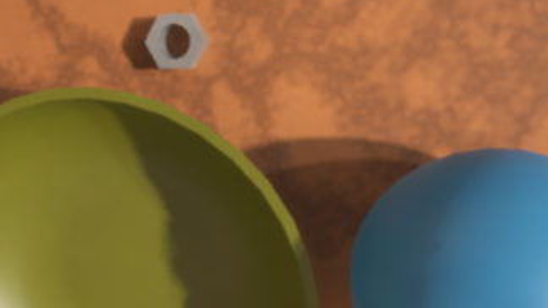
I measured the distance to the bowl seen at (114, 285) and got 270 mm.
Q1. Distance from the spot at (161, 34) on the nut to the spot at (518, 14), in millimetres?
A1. 137

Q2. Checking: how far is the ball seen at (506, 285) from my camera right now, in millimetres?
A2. 166

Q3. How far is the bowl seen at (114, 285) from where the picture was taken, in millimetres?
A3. 270

